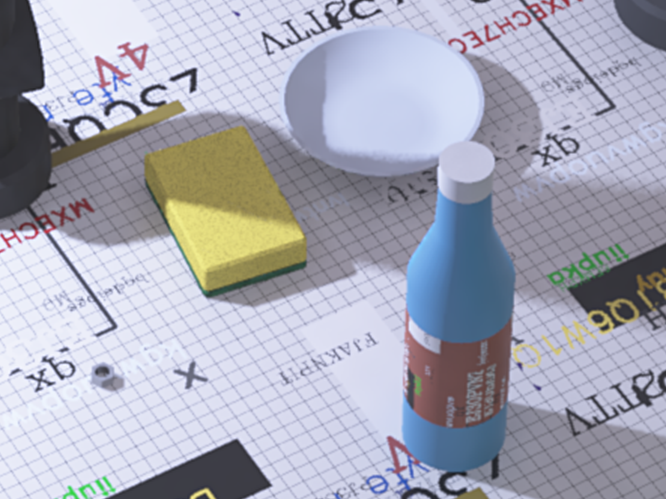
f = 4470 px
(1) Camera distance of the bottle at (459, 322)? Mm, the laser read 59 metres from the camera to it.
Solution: 59 metres can't be right. It looks like about 2.45 metres.
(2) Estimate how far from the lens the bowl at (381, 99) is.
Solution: 2.74 metres.
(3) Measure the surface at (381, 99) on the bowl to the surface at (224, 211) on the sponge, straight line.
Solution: 0.15 metres or so.
